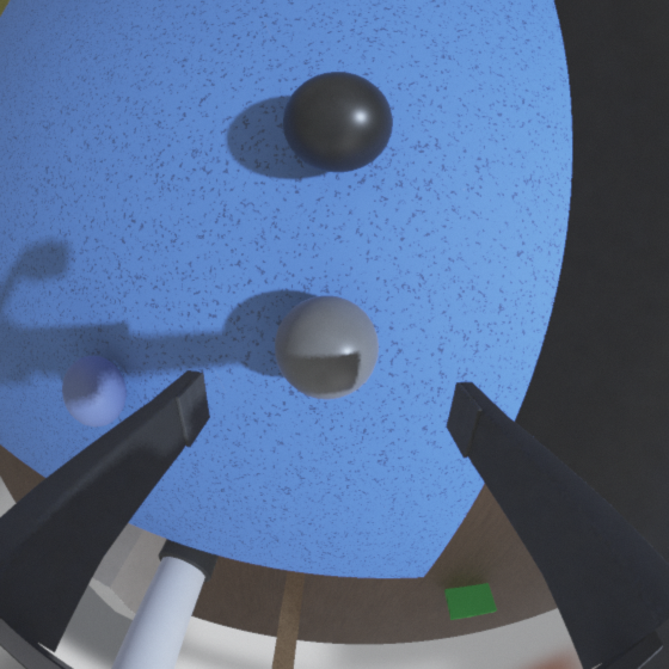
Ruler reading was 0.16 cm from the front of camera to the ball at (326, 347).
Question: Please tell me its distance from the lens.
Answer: I think there's been a mix-up: it looks like 0.16 m, not 0.16 cm.

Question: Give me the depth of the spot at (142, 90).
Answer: 0.165 m.

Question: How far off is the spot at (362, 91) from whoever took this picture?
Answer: 0.12 m.

